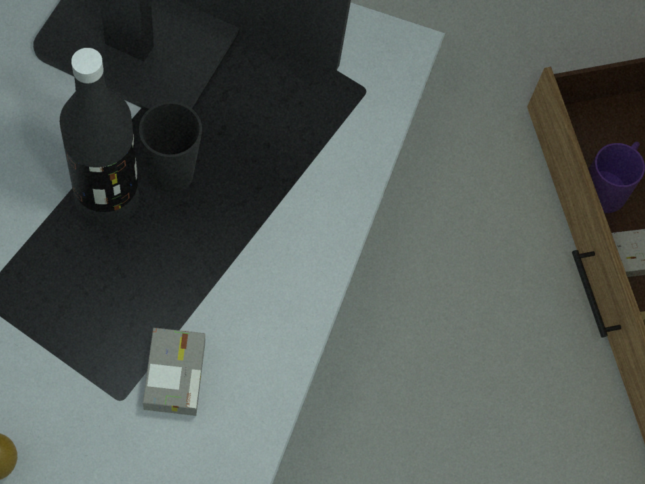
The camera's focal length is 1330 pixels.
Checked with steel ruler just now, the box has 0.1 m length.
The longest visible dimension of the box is 0.1 m.
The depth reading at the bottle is 1.5 m.
